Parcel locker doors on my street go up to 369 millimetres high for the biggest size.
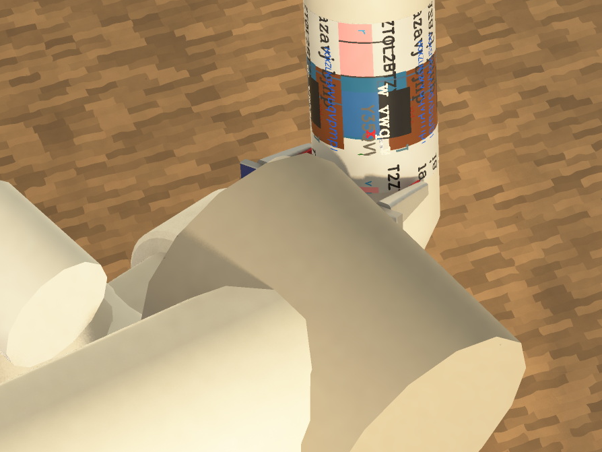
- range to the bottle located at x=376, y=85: 1379 millimetres.
